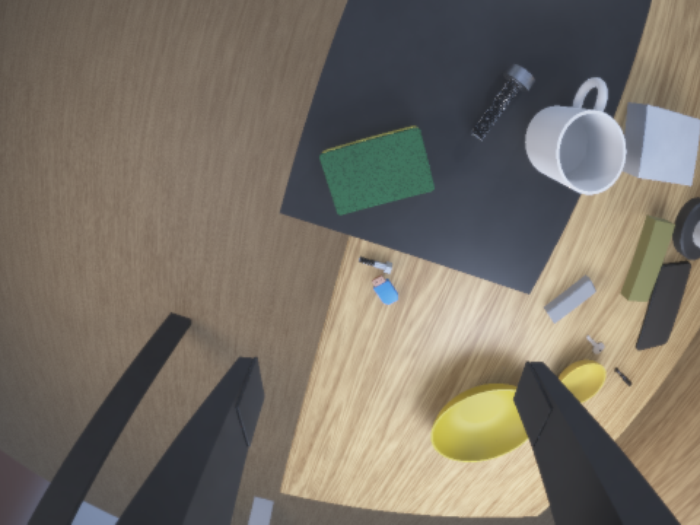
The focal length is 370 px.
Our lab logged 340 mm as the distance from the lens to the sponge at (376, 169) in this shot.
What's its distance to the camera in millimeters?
It's 340 mm away.
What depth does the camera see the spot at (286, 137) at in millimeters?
That's 1225 mm.
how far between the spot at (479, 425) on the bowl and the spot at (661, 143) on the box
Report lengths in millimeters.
465 mm
